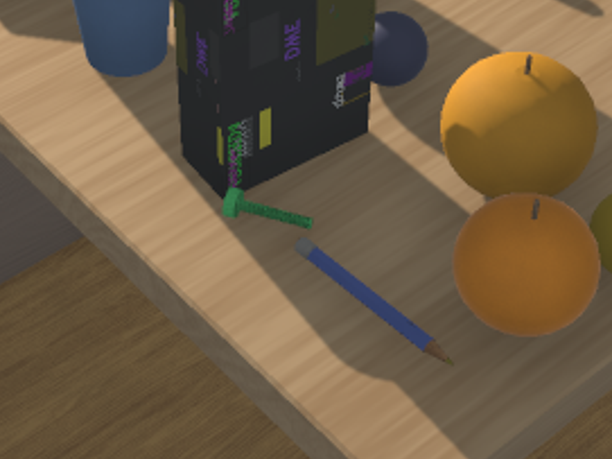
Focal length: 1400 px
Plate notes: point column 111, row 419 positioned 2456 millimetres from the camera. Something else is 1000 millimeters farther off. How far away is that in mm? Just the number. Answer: 3456
